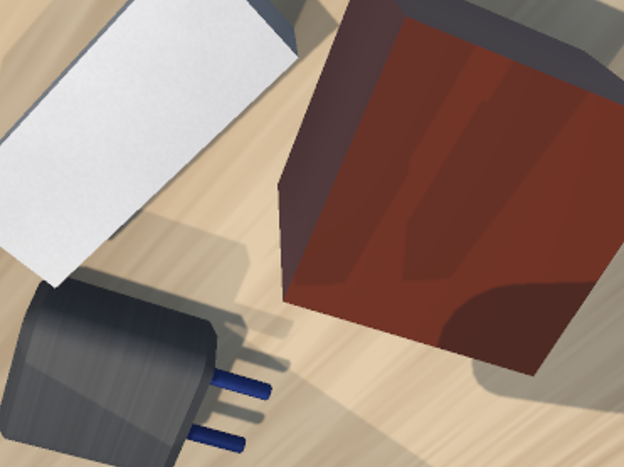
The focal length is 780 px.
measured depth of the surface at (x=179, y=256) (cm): 18.7
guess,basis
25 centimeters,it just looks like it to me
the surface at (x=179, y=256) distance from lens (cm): 18.7
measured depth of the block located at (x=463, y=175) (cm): 12.6
